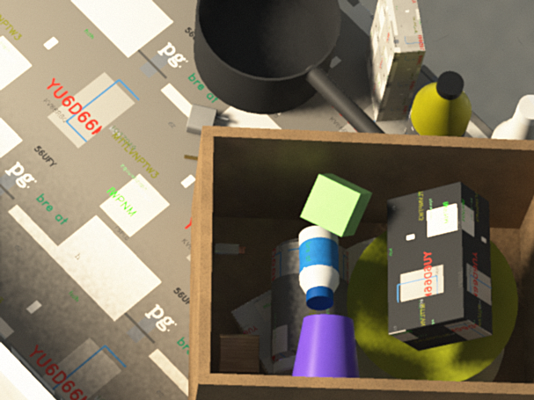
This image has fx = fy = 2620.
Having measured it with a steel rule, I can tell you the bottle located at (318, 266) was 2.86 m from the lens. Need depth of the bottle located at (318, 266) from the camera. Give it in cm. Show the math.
Distance = 286.0 cm (as stated)
So the depth is 286.0 cm.
